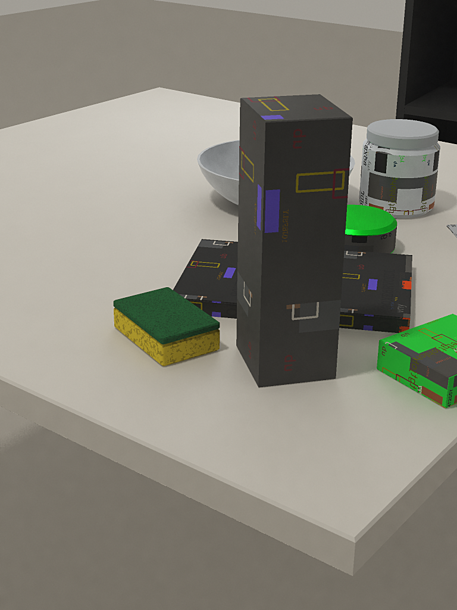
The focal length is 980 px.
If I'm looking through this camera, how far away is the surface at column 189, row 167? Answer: 129.2 cm, roughly.
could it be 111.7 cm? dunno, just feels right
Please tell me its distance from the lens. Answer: The camera is 129.2 cm from the surface at column 189, row 167.
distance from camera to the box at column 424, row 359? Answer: Its depth is about 76 cm.
